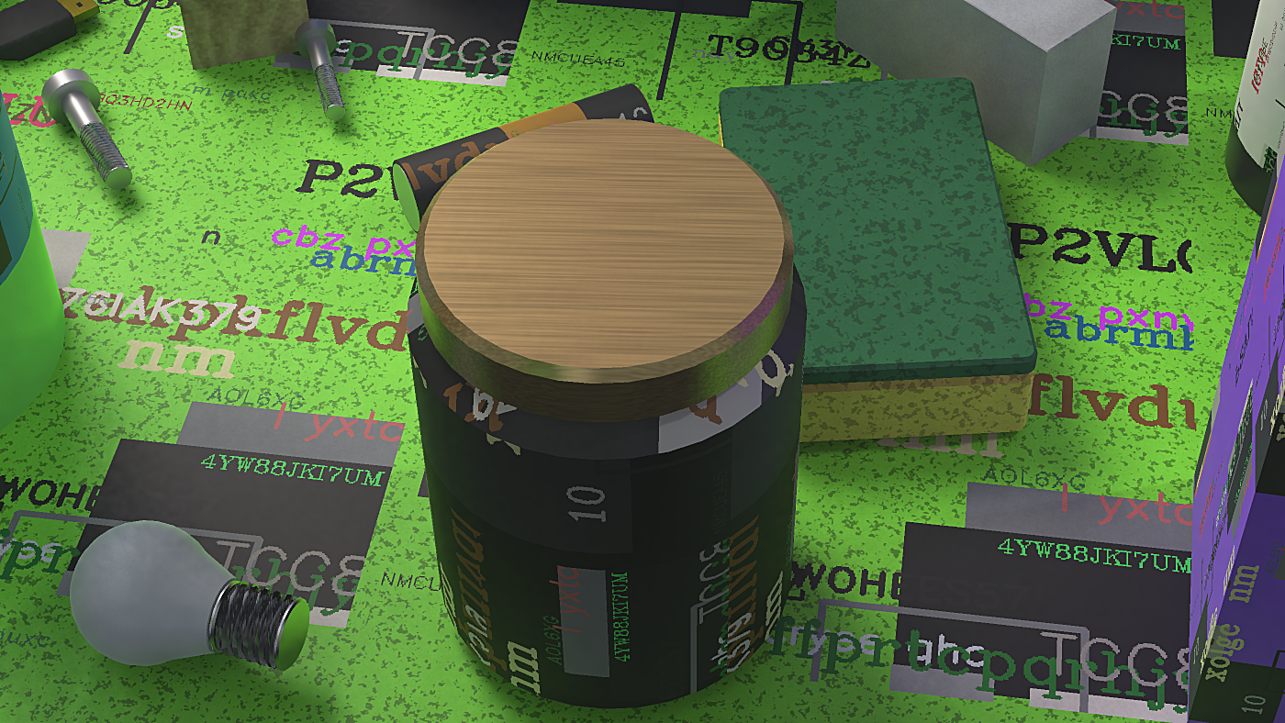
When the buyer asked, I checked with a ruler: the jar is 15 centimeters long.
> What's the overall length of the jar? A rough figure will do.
15 centimeters.
